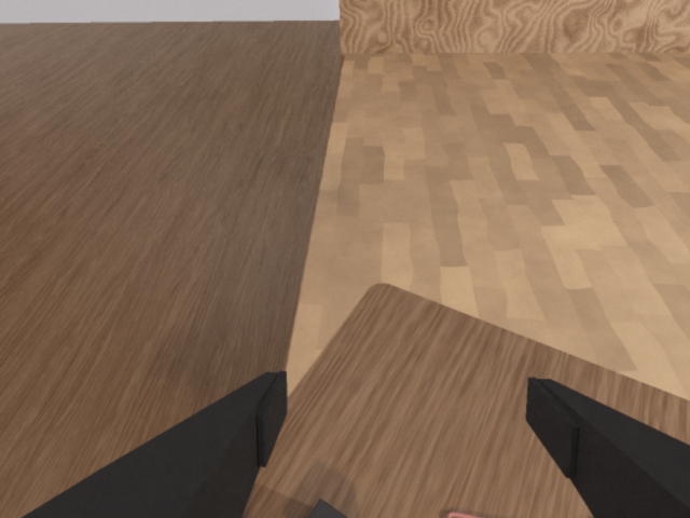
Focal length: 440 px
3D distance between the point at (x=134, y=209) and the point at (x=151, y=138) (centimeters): 66.4
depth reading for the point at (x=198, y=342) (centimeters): 136
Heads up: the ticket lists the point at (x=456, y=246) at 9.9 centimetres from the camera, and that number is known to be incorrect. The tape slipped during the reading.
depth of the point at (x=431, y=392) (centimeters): 40.5
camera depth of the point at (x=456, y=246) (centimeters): 55.5
